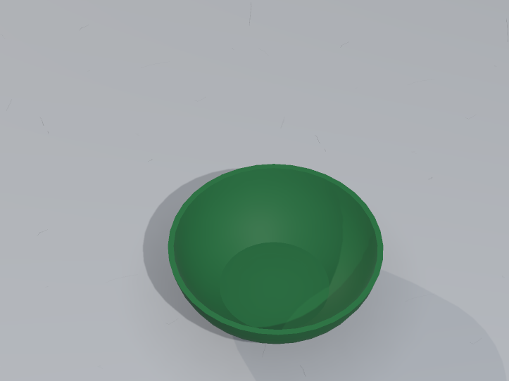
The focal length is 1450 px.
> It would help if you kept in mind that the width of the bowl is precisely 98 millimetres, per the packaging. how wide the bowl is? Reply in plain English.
The bowl measures 98 millimetres across.
